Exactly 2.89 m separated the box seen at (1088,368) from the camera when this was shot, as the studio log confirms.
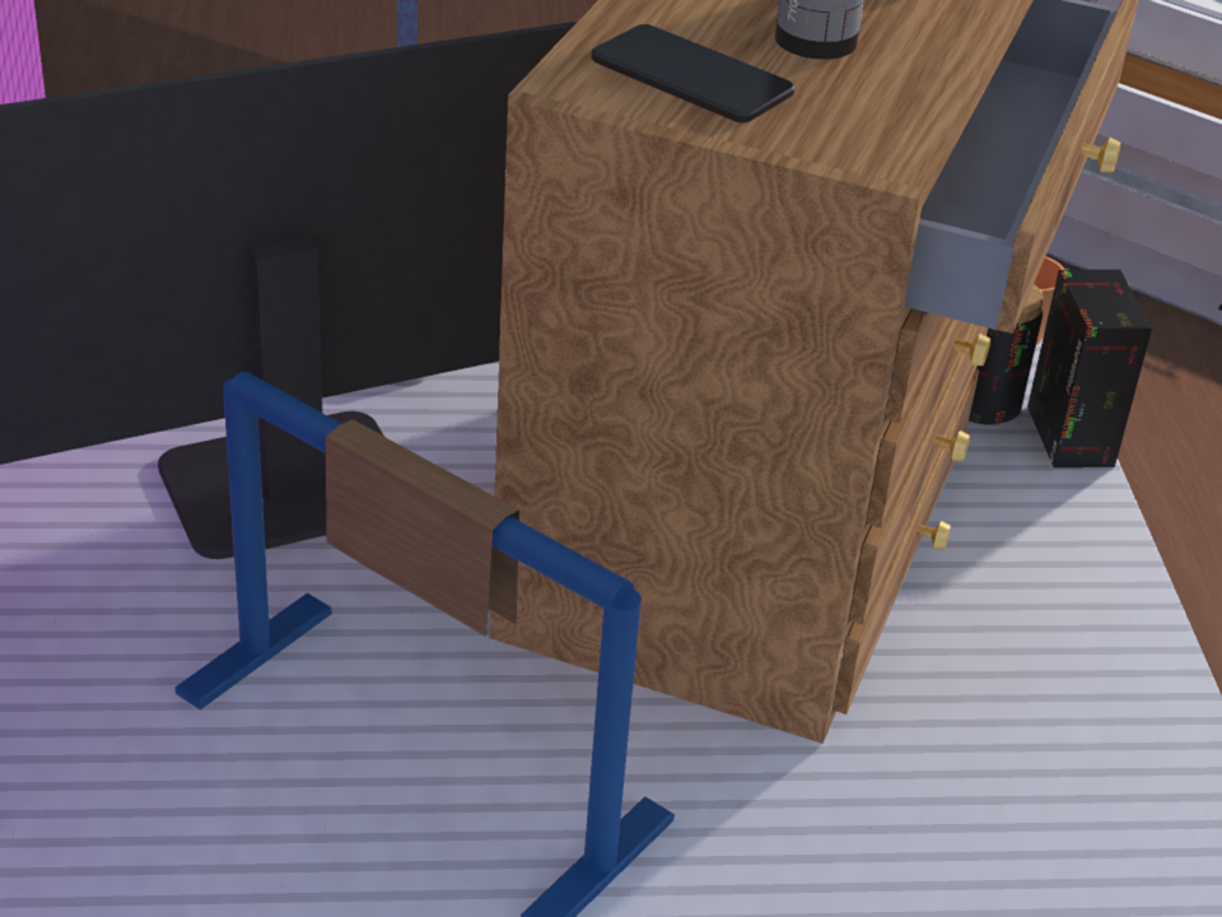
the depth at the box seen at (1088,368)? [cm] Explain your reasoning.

Distance = 289.0 cm (your figure)
Answer: 289.0 cm
